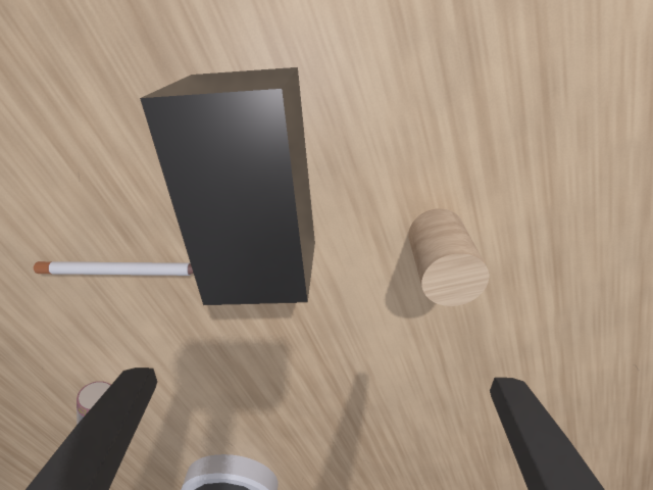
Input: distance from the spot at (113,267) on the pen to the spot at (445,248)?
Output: 20cm
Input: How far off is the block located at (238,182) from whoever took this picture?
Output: 16cm
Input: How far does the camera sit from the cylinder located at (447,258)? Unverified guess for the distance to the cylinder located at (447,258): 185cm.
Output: 18cm
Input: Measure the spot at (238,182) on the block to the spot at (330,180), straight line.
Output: 7cm
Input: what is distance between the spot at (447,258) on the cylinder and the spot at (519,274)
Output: 9cm
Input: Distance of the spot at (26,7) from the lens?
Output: 18cm
